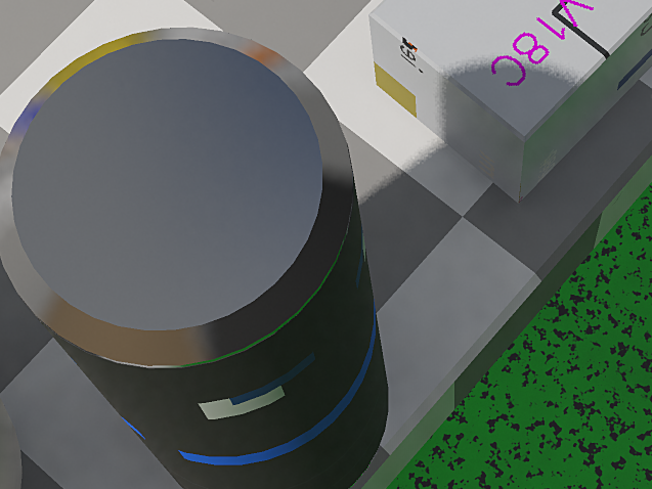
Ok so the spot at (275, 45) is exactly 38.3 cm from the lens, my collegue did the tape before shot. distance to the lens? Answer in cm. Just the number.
38.3
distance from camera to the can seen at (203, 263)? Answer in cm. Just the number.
22.2
